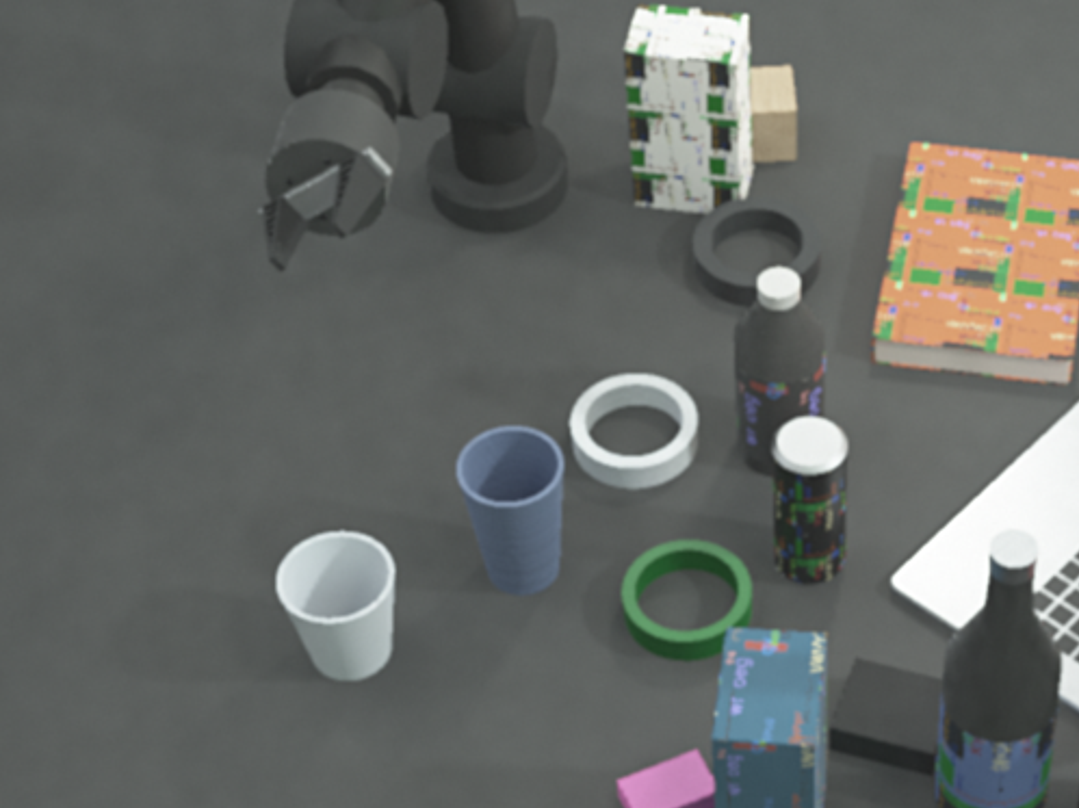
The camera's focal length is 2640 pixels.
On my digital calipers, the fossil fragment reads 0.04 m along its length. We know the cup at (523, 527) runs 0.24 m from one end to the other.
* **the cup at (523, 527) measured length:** 0.24 m.
